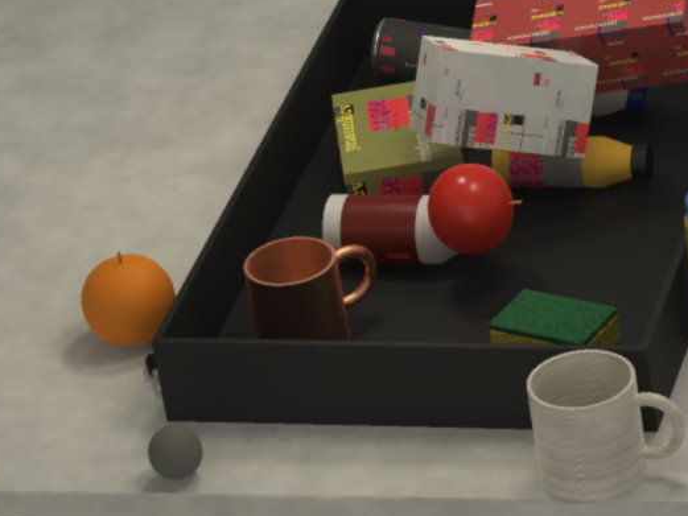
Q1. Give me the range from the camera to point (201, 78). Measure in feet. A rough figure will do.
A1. 13 feet

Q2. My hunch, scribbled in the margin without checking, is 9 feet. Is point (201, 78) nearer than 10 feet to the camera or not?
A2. no

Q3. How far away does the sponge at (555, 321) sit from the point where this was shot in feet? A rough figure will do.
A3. 11 feet

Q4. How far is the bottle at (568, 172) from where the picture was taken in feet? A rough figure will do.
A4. 12 feet

